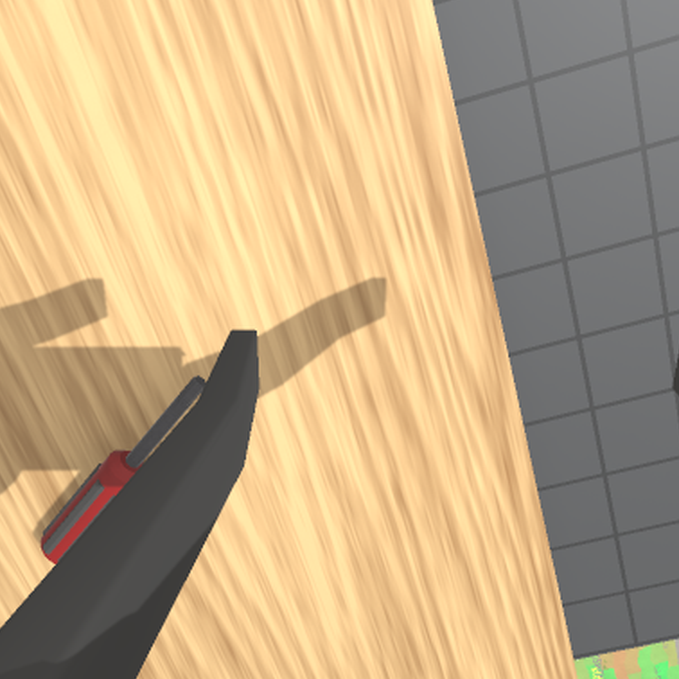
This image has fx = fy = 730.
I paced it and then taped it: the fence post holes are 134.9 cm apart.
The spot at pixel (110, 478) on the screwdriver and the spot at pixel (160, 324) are 5.9 cm apart.
